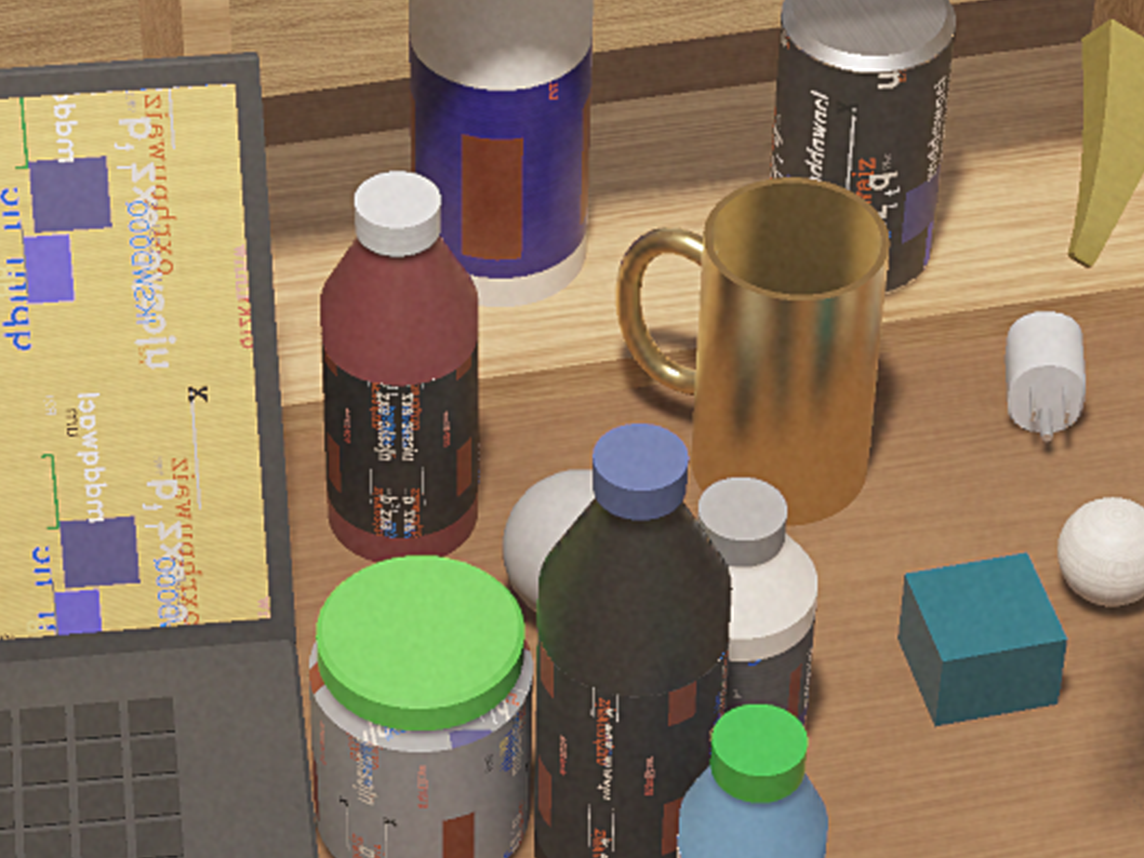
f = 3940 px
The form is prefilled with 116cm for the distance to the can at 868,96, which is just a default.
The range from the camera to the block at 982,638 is 140cm.
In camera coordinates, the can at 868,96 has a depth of 147cm.
